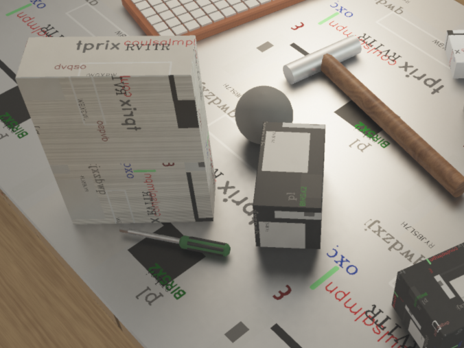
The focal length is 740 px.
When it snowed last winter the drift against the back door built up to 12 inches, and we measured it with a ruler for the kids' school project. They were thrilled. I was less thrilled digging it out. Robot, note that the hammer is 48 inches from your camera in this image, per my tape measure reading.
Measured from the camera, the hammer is 48 inches away.
